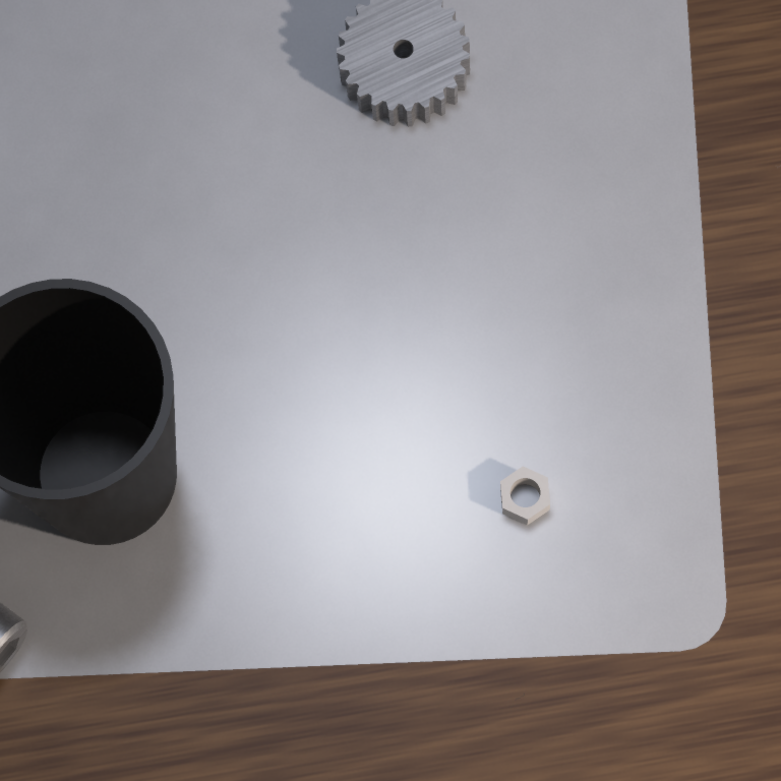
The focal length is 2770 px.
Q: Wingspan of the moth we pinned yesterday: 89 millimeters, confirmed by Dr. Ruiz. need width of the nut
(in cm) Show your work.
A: Depth ≈ 92.7 cm
Edge pixels: (502, 497), (548, 493)
Apparent size = sqrt((548 - 502)^2 + (497 - 493)^2) = 46 px
Physical size = depth * apparent size / focal length = 92.7 * 46 / 2770 = 1.5 cm
